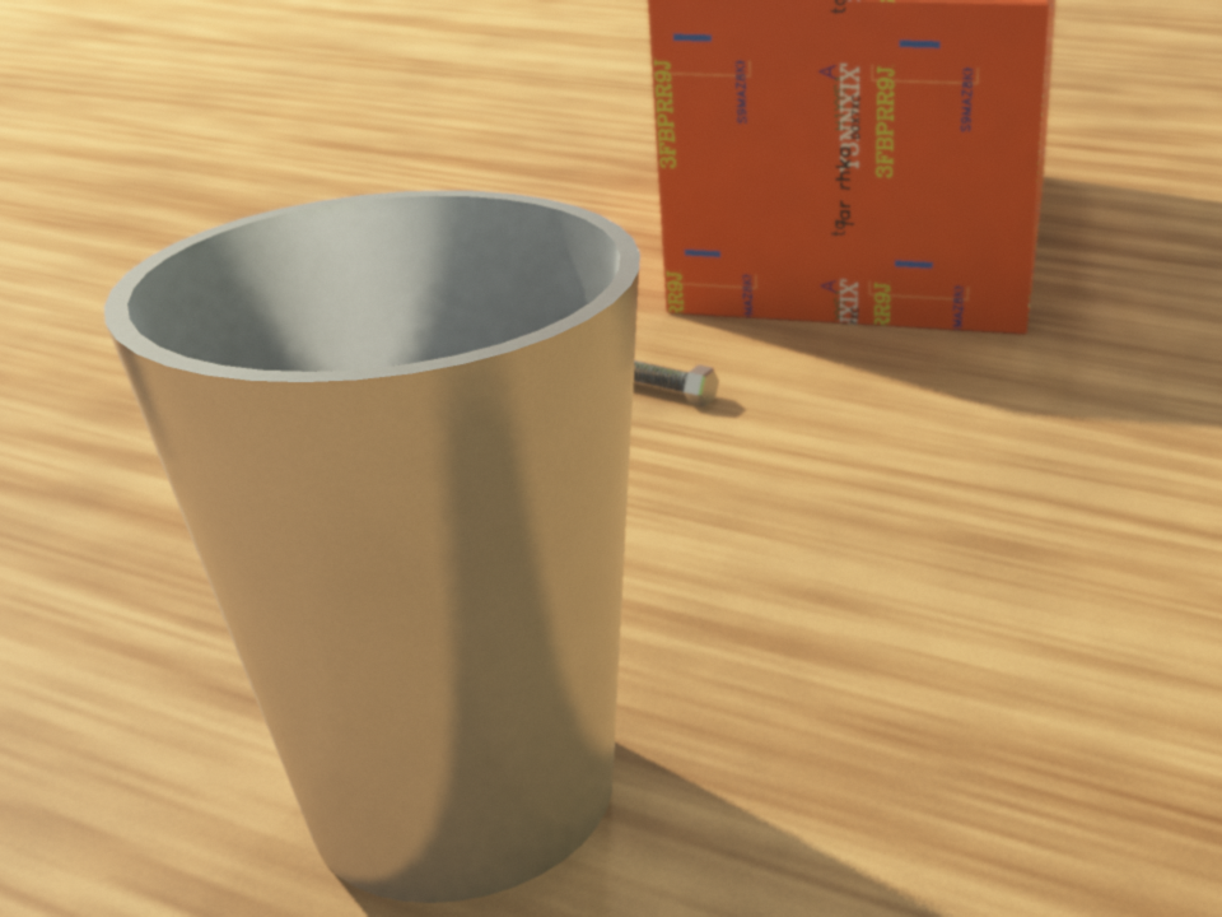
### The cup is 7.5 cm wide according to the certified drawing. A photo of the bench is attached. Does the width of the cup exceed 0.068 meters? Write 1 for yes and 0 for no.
1

